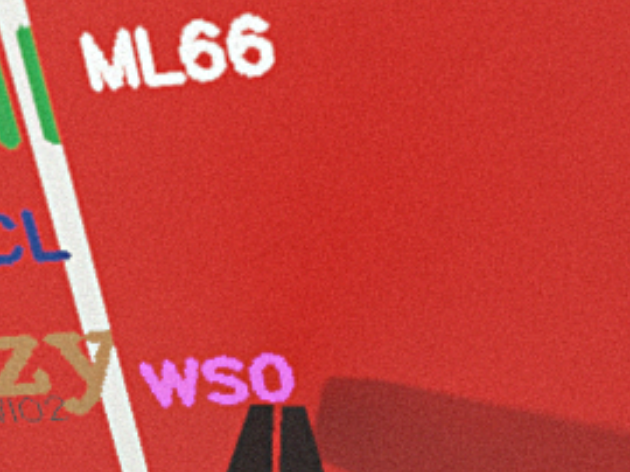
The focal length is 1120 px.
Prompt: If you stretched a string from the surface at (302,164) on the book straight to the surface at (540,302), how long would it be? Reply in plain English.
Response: The straight-line distance between the surface at (302,164) on the book and the surface at (540,302) is 1.3 inches.

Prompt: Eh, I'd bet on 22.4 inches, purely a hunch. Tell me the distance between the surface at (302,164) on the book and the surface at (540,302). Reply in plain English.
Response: As the crow flies, the surface at (302,164) on the book to the surface at (540,302) is 1.3 inches.

